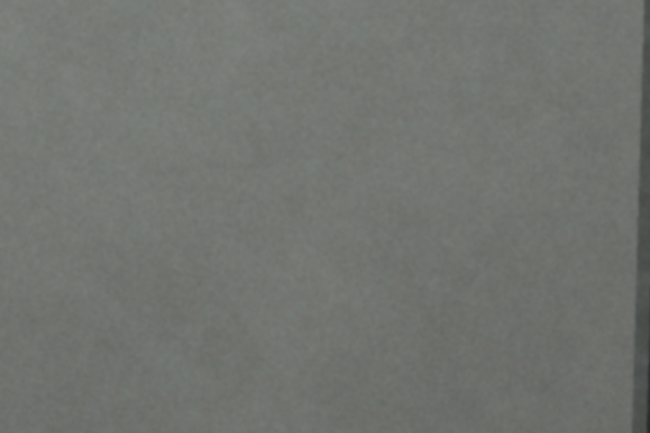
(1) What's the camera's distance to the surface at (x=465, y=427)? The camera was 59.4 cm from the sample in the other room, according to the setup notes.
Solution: Roughly 32 cm.
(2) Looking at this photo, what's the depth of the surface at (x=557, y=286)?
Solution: 30.5 cm, roughly.
